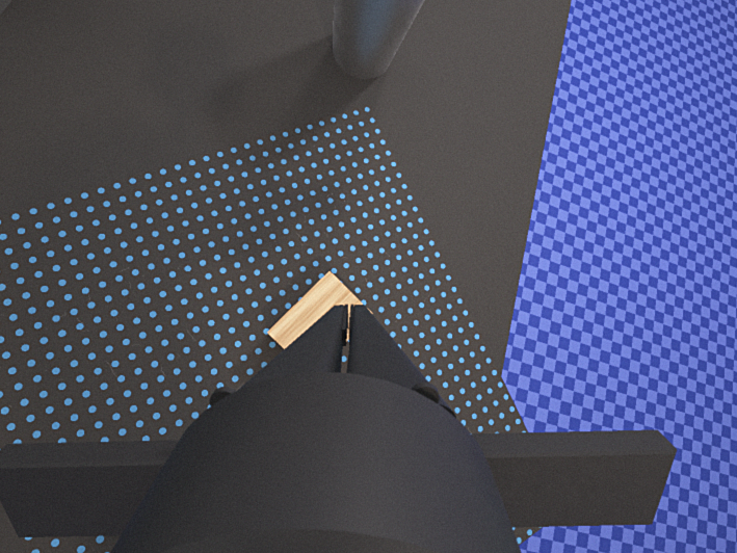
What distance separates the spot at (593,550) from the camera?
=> 1012 mm
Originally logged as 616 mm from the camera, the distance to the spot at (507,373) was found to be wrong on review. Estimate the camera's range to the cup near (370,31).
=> 277 mm
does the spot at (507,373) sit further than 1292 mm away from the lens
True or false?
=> false
